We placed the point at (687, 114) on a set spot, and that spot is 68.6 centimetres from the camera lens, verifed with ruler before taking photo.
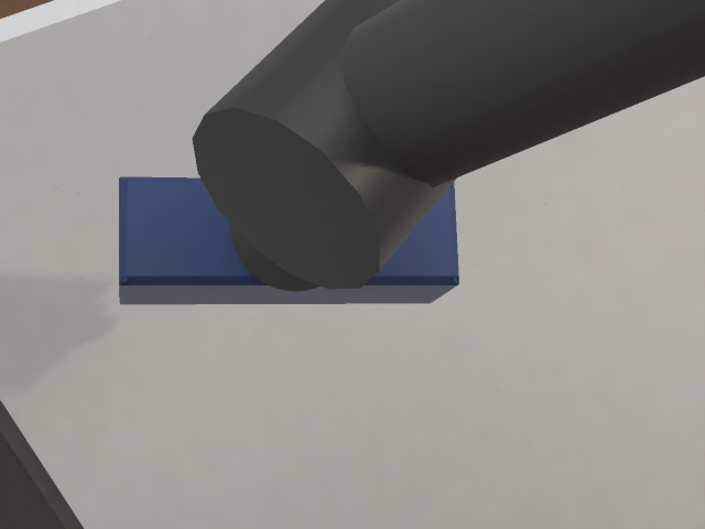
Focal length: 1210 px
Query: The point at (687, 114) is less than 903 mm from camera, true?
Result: yes
